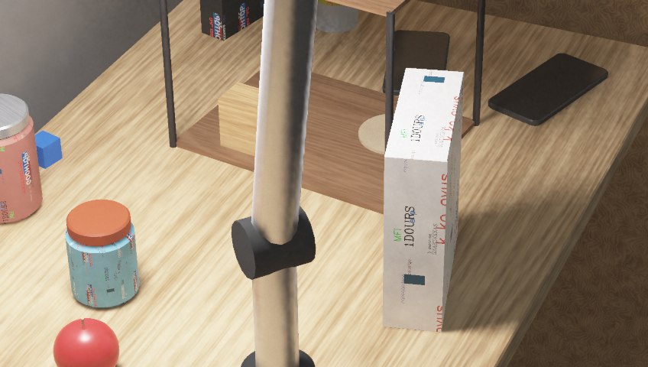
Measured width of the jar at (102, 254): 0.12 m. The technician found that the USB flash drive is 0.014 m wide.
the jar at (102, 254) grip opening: 0.12 m
